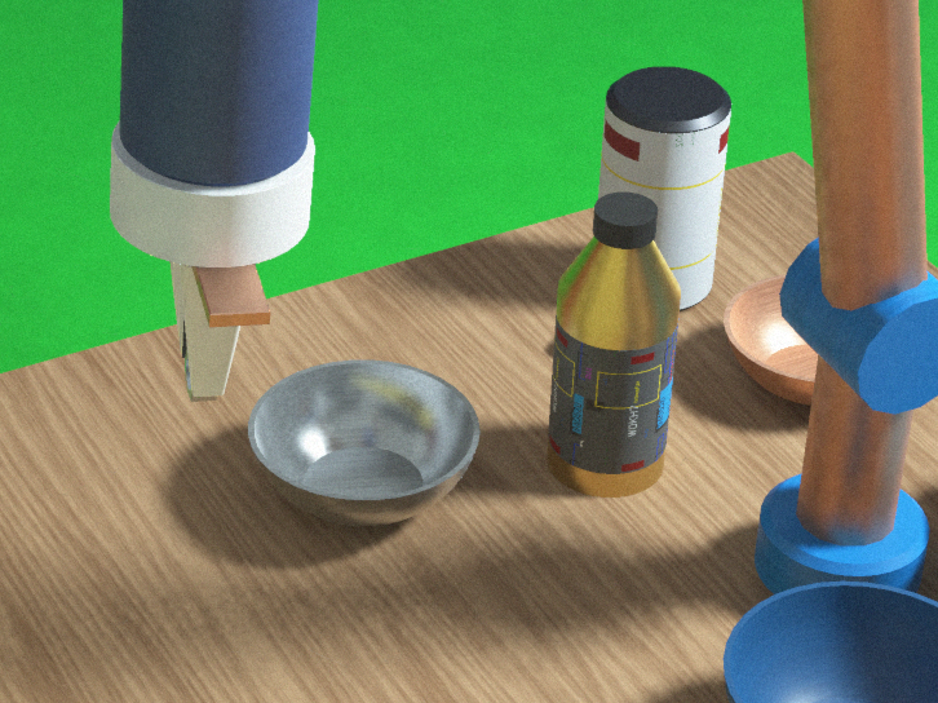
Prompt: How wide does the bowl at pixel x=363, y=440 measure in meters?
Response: 0.11 meters

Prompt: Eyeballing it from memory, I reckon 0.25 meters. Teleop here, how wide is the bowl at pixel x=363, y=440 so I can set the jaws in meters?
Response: 0.11 meters

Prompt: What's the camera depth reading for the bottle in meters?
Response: 1.24 meters

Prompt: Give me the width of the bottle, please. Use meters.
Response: 0.06 meters

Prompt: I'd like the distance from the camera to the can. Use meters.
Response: 1.35 meters

